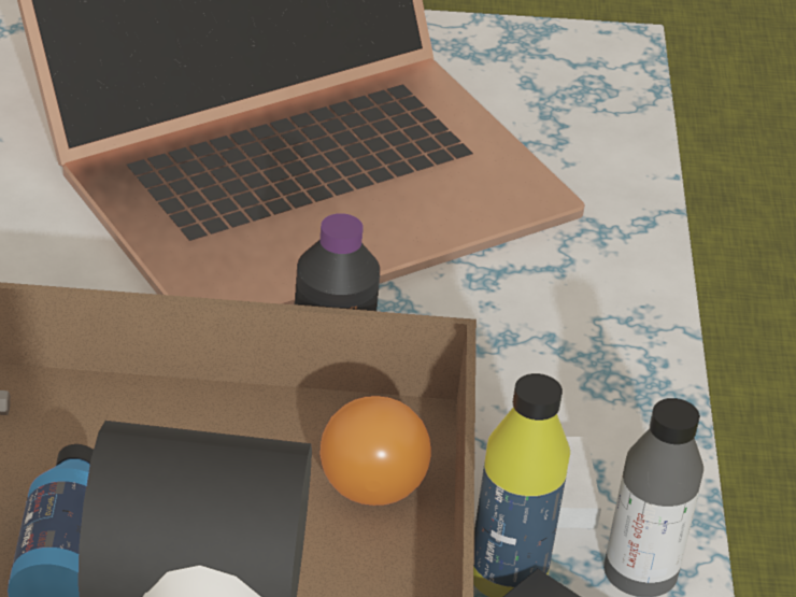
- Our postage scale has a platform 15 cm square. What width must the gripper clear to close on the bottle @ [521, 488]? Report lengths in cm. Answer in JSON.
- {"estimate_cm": 5}
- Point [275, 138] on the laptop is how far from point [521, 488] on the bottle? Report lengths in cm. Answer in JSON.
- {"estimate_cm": 53}
